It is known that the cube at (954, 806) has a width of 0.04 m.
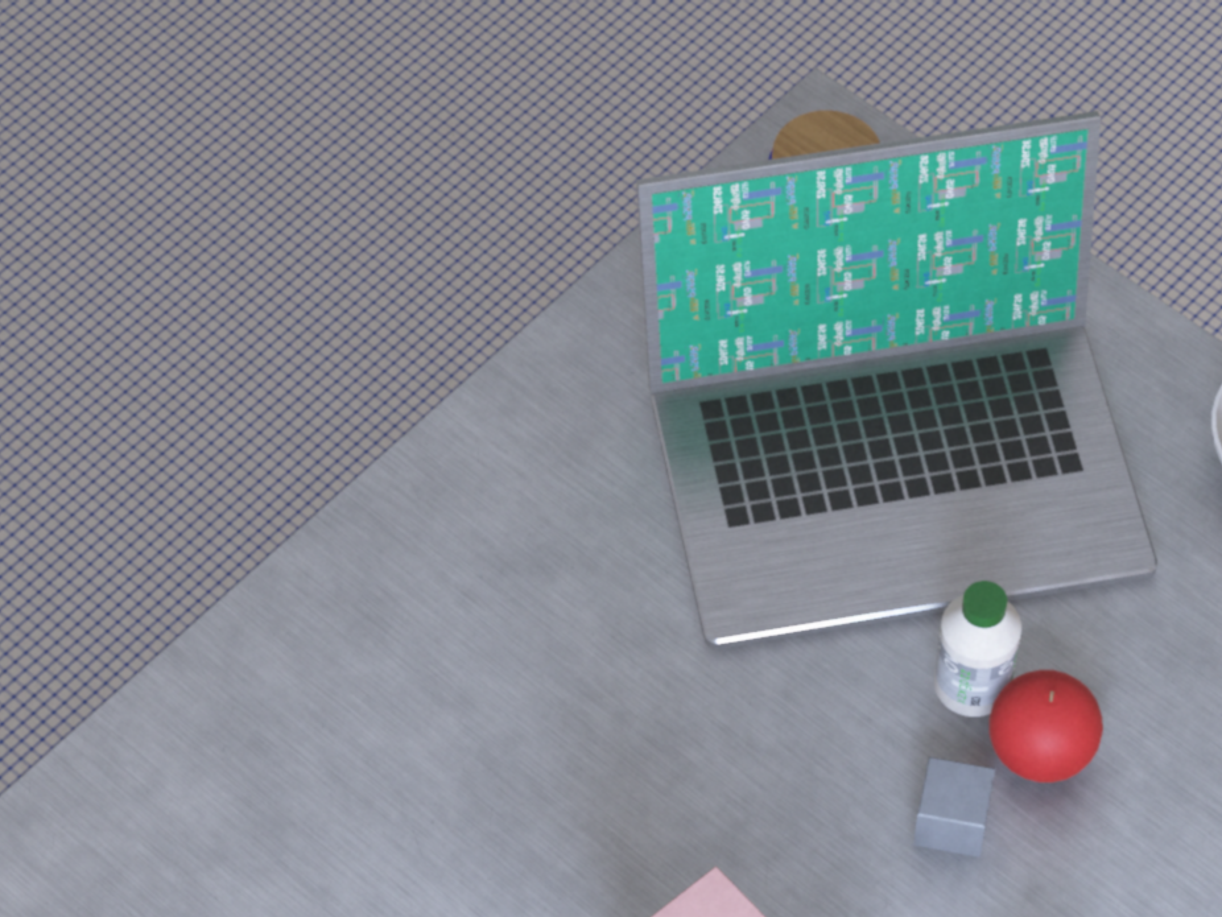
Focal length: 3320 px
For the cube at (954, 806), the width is 0.04 m.
